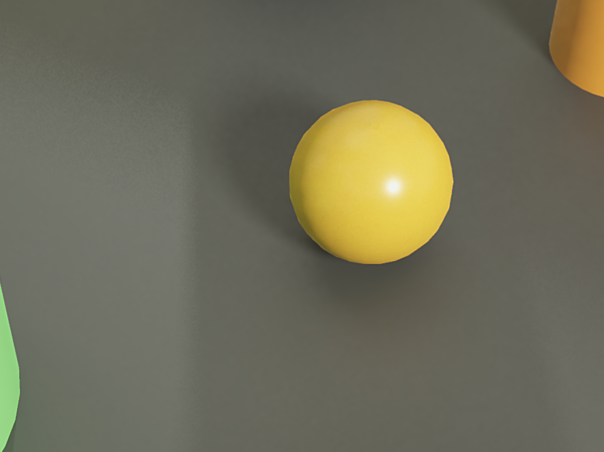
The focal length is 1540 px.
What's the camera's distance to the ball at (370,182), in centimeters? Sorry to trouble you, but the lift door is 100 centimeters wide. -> around 38.1 centimeters
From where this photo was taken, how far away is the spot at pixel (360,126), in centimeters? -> around 38.6 centimeters
